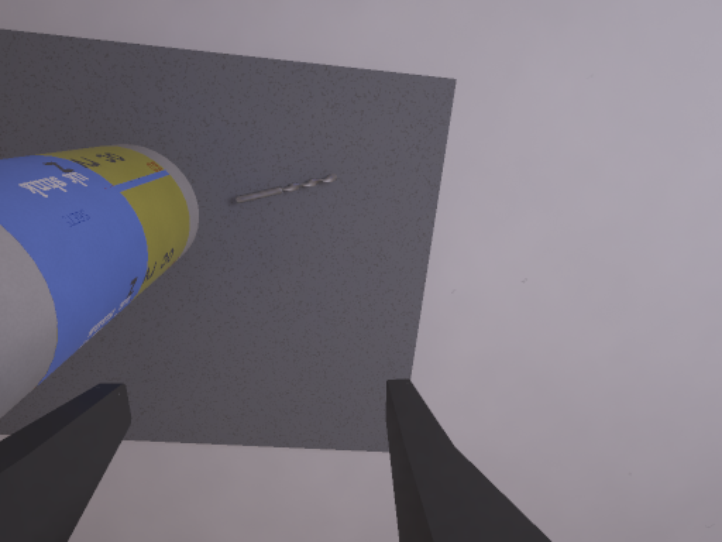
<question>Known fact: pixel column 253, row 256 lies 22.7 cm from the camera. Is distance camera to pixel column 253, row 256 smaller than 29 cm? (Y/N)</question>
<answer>Y.</answer>
